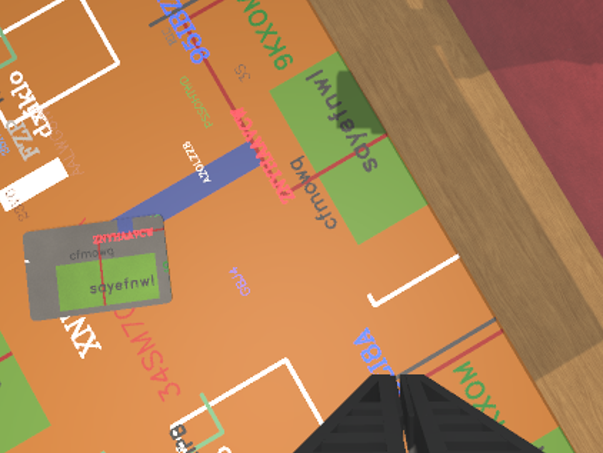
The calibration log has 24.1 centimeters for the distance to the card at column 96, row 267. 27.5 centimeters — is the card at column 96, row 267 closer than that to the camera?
Yes
